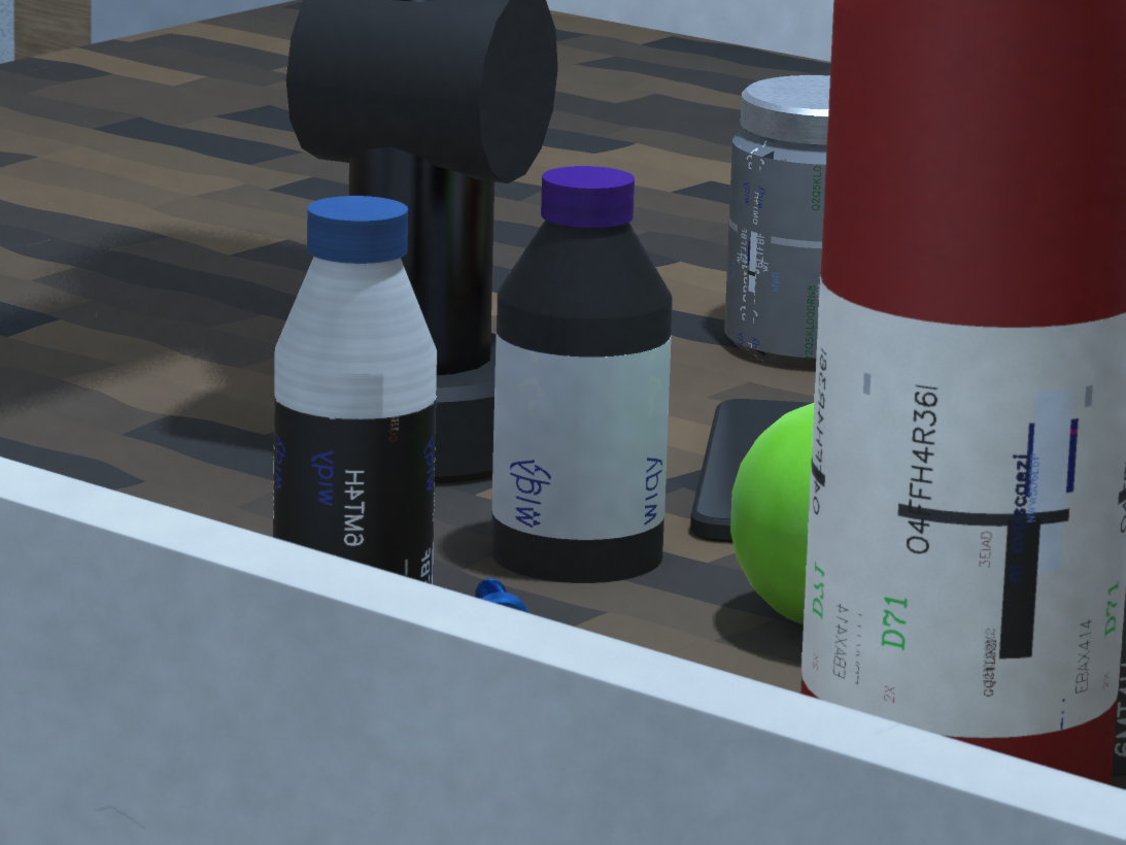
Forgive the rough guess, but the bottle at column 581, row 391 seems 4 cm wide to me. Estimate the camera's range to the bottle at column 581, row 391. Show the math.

Real span ≈ 5.6 cm
Opposite edges: (495, 372), (668, 377)
Apparent span = √((668 − 495)² + (377 − 372)²) = 173 px
Focal length ≈ 4140 px
Depth = focal length × real span ÷ apparent span = 4140 × 5.6 ÷ 173 = 134.0 cm
